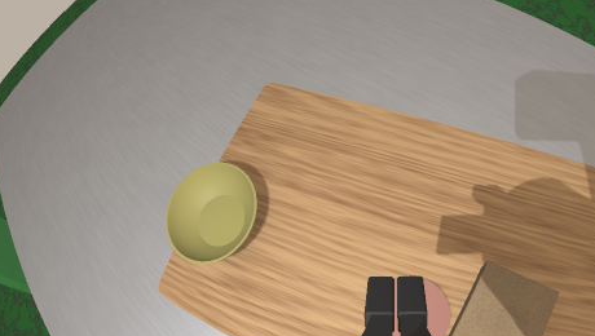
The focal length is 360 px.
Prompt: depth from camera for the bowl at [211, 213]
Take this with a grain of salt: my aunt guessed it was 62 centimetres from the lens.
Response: 46.3 centimetres

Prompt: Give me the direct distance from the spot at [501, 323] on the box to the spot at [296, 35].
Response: 52.4 centimetres

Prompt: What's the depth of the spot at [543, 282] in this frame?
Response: 30.9 centimetres

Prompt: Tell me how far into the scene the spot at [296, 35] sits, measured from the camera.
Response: 58.7 centimetres

